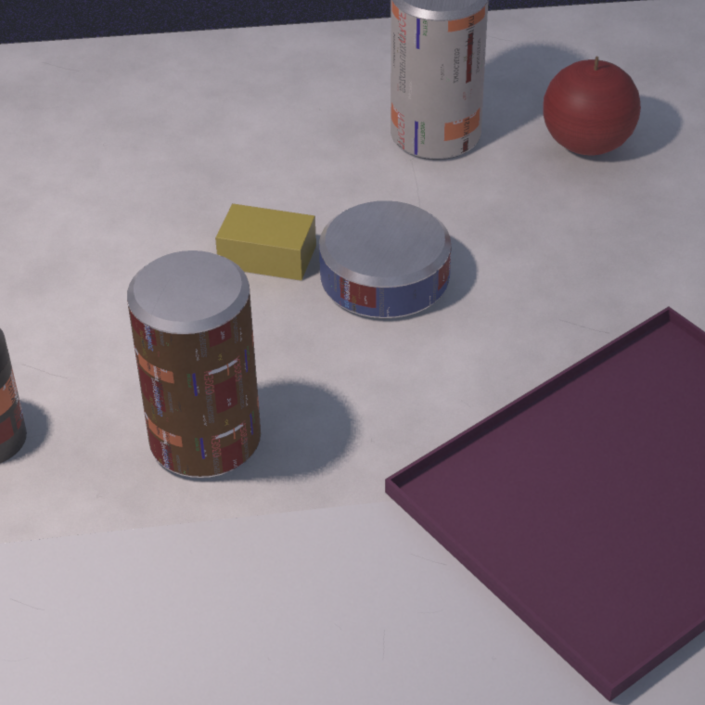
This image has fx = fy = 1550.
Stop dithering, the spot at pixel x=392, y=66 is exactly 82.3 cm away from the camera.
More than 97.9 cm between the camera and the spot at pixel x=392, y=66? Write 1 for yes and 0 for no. 0
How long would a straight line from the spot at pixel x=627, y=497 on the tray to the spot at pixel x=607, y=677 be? about 9.4 cm
